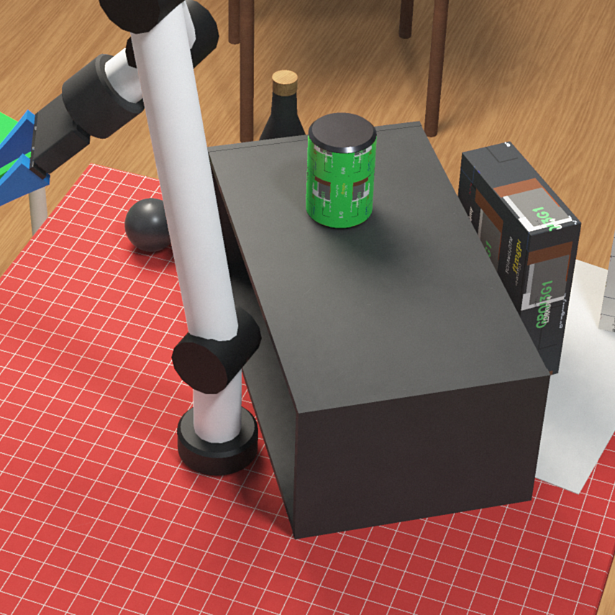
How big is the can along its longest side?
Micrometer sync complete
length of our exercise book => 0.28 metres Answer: 0.13 metres
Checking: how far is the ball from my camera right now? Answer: 2.15 metres
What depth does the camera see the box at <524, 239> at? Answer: 1.89 metres
